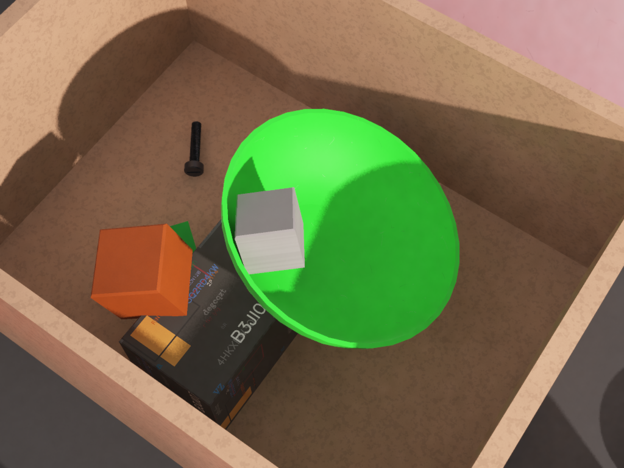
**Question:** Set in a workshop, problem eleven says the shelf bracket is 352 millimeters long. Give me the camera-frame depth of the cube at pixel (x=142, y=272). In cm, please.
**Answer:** 53.6 centimeters

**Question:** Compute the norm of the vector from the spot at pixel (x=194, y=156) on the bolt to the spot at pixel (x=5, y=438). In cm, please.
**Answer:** 24.9 centimeters

